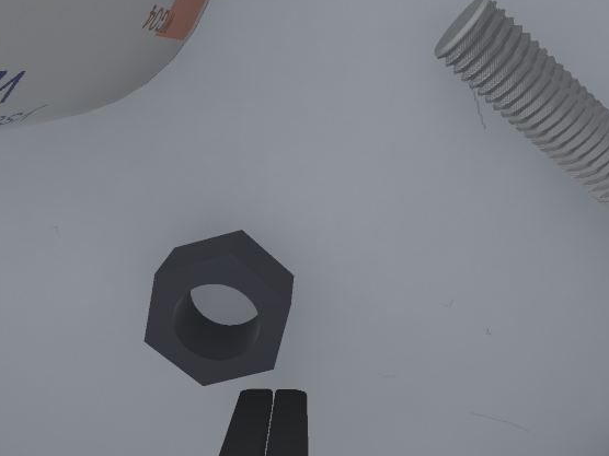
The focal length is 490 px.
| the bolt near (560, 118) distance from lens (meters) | 0.08 |
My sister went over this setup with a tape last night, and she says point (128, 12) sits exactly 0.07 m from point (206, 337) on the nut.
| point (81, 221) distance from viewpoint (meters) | 0.11 |
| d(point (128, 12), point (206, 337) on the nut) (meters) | 0.07 |
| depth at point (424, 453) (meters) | 0.13 |
